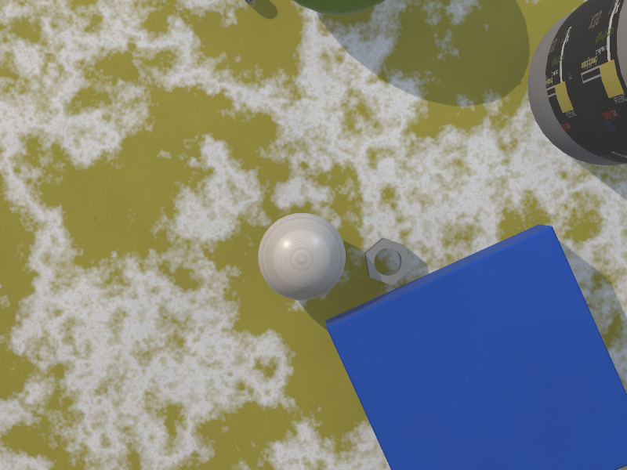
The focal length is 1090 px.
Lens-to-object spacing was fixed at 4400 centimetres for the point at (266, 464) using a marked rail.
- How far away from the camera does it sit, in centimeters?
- 4400 centimetres can't be right. It looks like about 51.9 centimetres.
